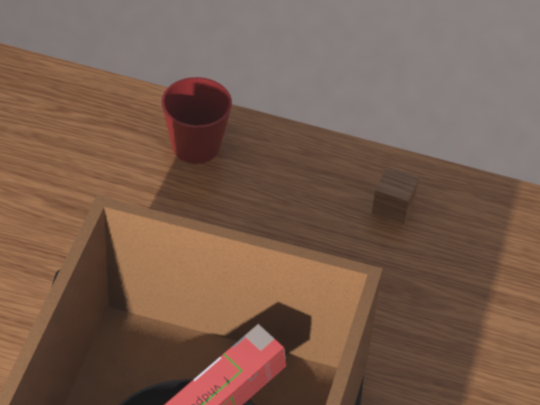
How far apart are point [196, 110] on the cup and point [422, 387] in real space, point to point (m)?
0.4 metres

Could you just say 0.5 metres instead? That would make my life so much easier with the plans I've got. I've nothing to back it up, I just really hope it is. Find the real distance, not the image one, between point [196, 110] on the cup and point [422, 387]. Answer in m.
0.4 metres

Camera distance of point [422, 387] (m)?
1.7 metres

